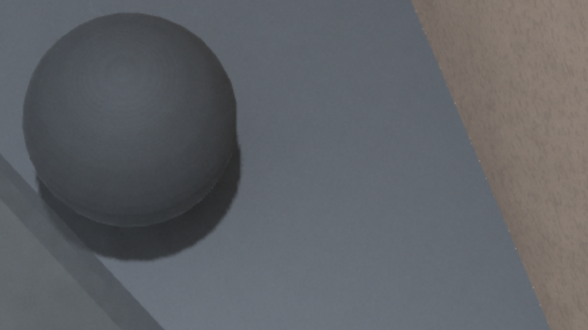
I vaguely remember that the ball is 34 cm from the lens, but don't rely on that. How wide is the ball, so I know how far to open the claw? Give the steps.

Depth ≈ 28.6 cm
Opposite edges: (23, 119), (236, 119)
Span in pixels = 236 - 23 = 213 px
Focal length ≈ 1590 px
Actual span = depth × span in pixels / focal length = 28.6 × 213 / 1590 = 3.8 cm
